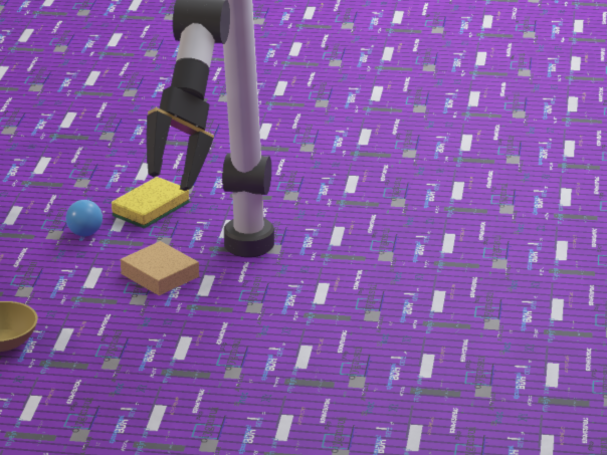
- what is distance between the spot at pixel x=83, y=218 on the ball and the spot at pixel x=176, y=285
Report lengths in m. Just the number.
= 0.21
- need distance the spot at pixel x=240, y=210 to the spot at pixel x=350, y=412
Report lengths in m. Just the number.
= 0.47
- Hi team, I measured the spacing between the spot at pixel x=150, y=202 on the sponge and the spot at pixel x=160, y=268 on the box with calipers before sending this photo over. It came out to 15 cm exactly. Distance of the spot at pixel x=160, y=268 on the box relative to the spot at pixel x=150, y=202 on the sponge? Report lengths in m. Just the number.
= 0.15
